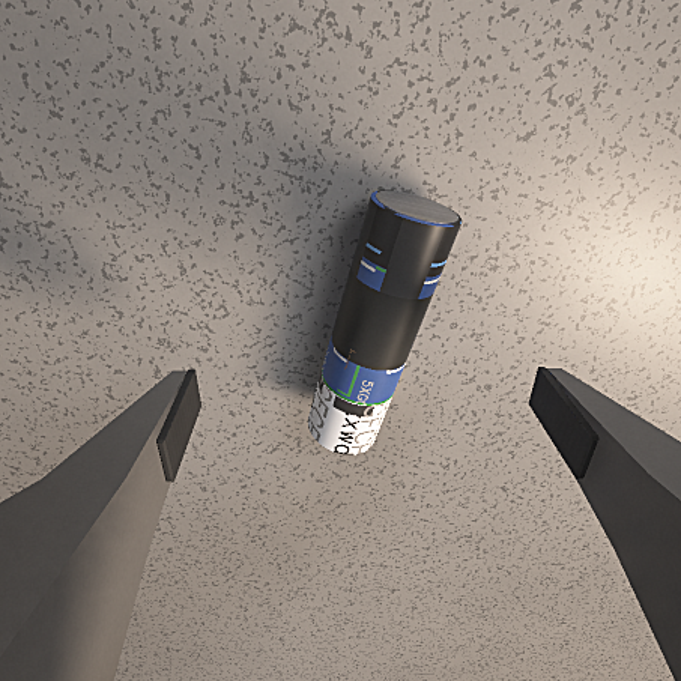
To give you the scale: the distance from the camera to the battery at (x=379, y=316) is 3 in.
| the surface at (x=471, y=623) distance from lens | 7 in |
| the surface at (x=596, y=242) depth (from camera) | 3 in |
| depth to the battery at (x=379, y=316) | 3 in |
